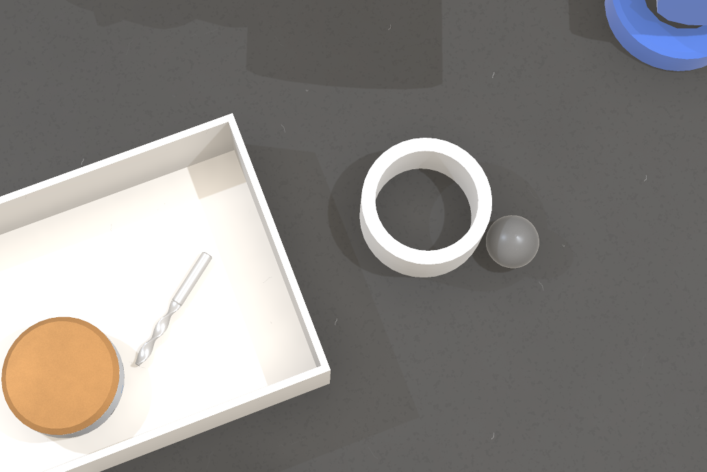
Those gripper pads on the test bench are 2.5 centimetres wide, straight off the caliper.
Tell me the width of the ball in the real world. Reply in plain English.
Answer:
Something like 3.9 centimetres.
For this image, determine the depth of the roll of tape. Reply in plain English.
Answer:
About 104.4 centimetres from the camera.
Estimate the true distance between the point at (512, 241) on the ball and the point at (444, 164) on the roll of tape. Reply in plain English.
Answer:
approx 8 centimetres
